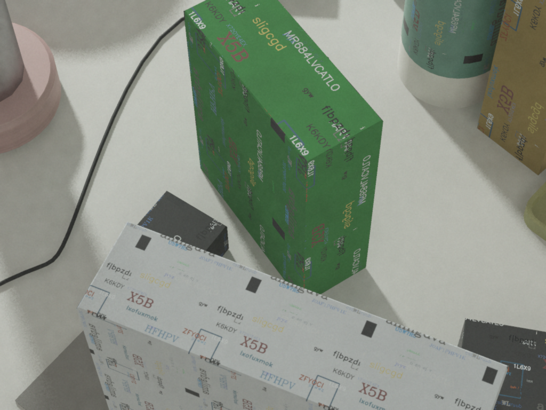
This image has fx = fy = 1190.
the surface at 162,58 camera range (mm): 1024
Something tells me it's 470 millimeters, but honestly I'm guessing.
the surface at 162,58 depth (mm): 1024
